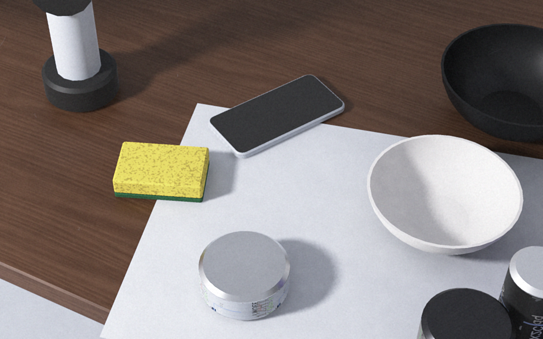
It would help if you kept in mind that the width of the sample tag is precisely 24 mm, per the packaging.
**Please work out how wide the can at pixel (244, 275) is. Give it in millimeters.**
Roughly 83 mm.

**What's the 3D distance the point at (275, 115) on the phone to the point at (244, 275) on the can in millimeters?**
Roughly 248 mm.

